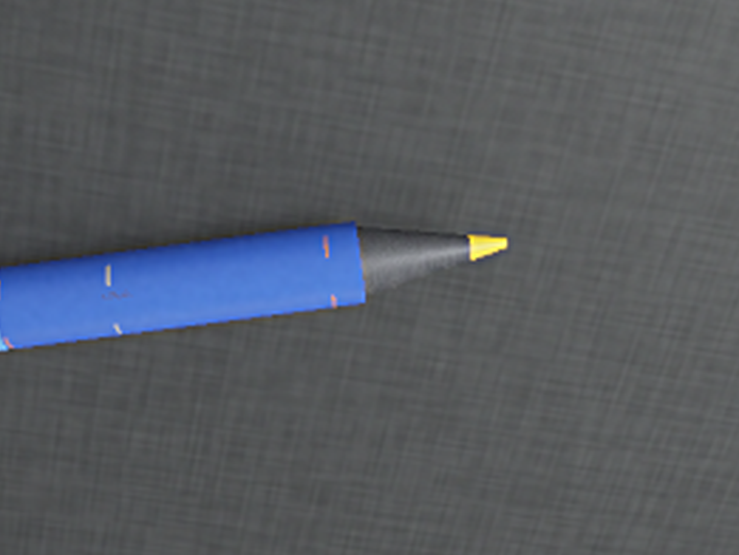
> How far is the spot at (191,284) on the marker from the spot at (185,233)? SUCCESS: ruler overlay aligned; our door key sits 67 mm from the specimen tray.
About 16 mm
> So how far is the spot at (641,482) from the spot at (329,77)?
About 121 mm
